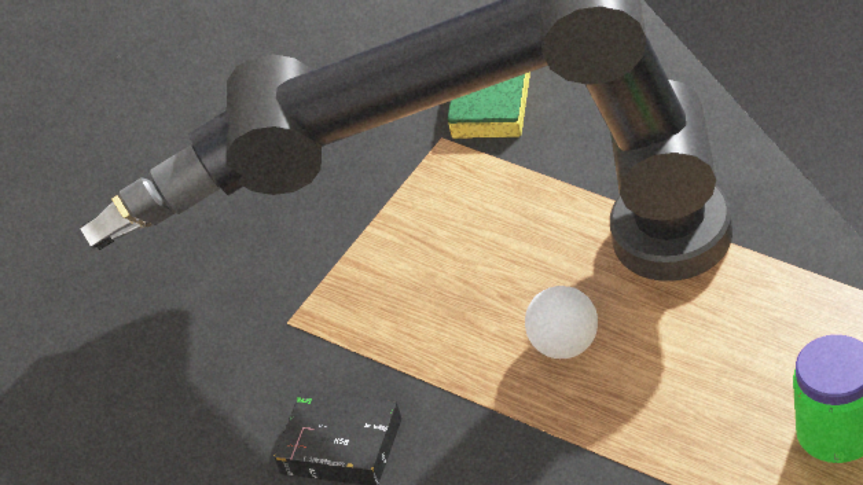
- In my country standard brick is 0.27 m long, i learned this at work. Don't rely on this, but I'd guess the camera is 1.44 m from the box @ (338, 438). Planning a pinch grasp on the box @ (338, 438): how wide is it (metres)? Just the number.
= 0.1
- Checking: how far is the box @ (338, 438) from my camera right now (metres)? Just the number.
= 1.96
